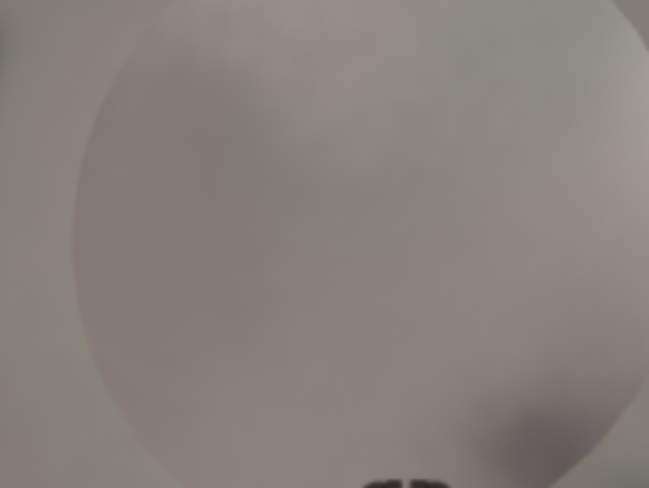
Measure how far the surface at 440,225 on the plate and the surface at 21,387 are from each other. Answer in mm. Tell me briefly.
Looks like 120 mm.
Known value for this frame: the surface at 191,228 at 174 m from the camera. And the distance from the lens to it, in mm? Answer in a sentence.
That 174 m doesn't fit this picture. I'd estimate 174 mm.
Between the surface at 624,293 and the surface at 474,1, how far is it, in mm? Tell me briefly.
Somewhere around 74 mm.
